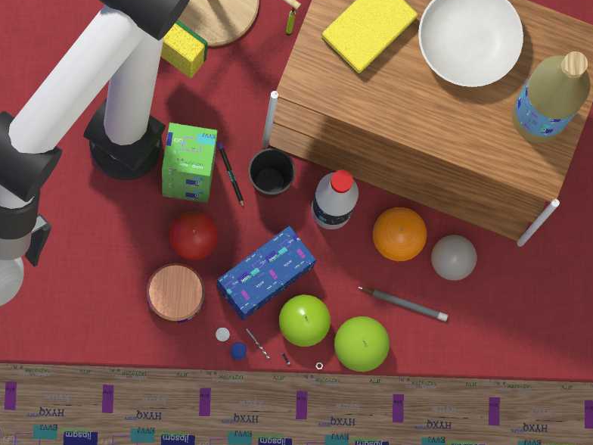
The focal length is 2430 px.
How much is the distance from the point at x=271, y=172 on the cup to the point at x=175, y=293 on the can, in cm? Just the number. 23
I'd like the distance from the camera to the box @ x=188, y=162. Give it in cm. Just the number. 339
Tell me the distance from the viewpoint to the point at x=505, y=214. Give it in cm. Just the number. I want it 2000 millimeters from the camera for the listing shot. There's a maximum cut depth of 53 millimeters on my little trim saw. 360
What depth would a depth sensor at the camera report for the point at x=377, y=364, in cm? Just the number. 351
